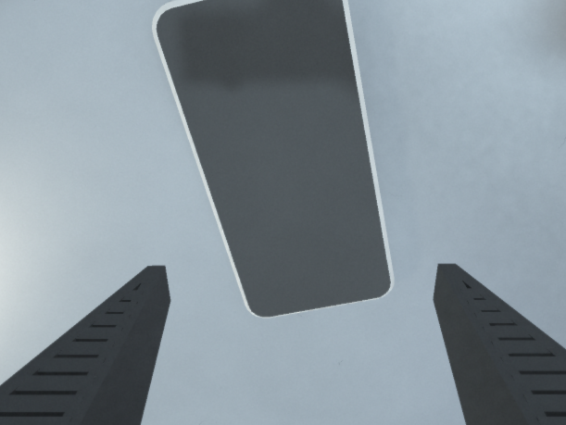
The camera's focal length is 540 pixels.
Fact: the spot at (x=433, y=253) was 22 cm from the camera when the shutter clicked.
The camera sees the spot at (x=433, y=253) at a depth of 22 cm.
